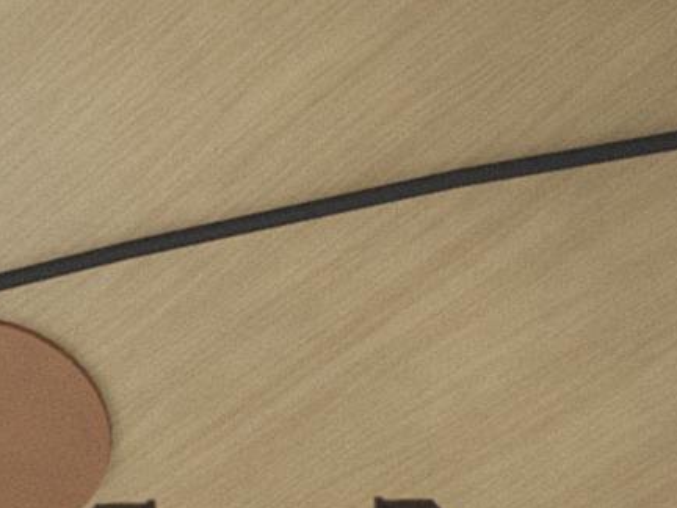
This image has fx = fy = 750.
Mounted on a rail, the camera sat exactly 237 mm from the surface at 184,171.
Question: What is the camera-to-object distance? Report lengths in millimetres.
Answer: 237

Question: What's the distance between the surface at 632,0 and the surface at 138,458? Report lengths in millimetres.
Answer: 225

